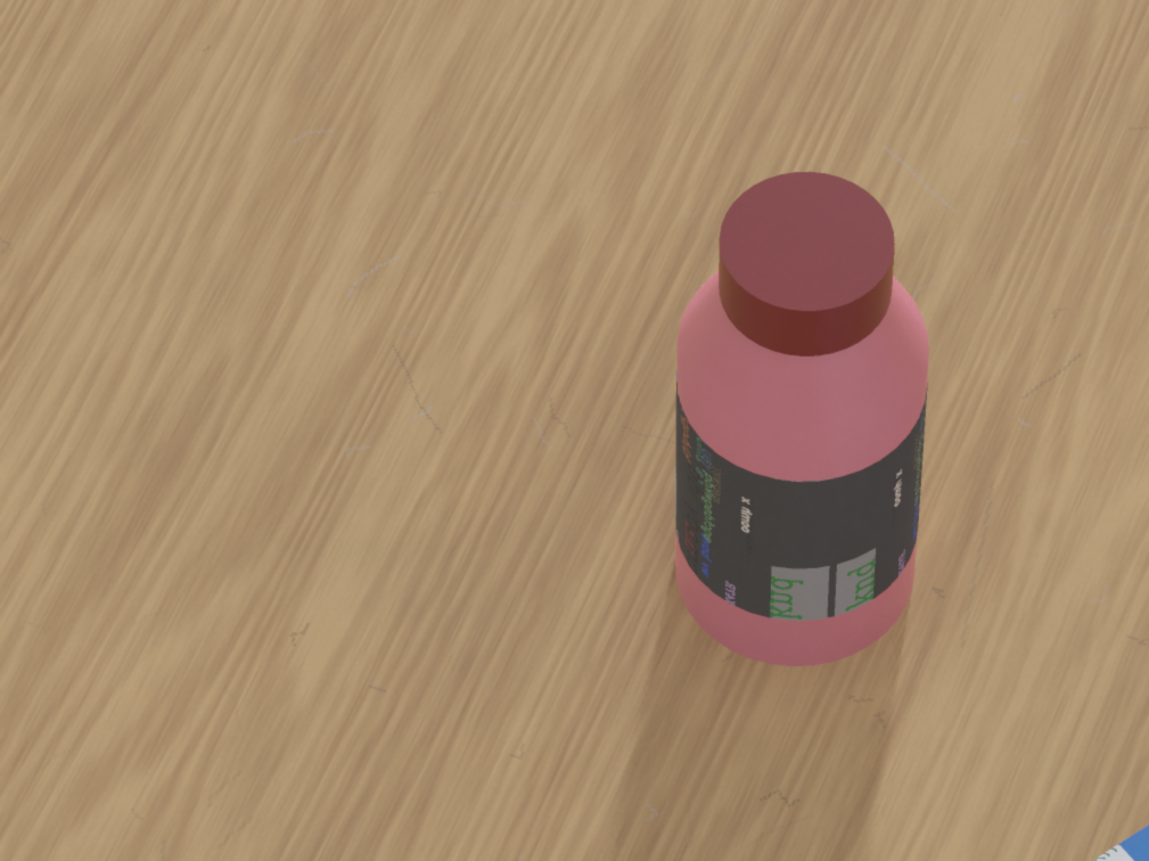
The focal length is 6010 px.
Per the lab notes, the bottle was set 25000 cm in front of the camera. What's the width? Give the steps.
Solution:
25000 cm can't be right, so I'll go by the picture.
Distance from the camera ~ 105.2 cm
Opposite edges: (677, 417), (925, 421)
Apparent span = sqrt((925 - 677)**2 + (421 - 417)**2) = 248 px
True span = distance from the camera * apparent span / focal length = 105.2 * 248 / 6010 = 4.3 cm
